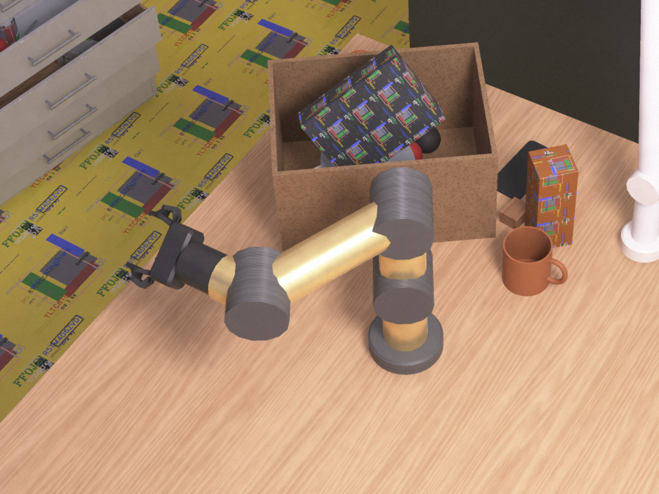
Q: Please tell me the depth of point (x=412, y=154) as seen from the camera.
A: Around 9.3ft.
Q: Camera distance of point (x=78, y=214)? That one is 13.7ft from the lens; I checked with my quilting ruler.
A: 13.7ft.
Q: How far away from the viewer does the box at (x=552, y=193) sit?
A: Around 8.8ft.
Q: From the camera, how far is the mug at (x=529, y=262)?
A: Around 9.1ft.
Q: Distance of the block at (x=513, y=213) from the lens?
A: Around 9.3ft.
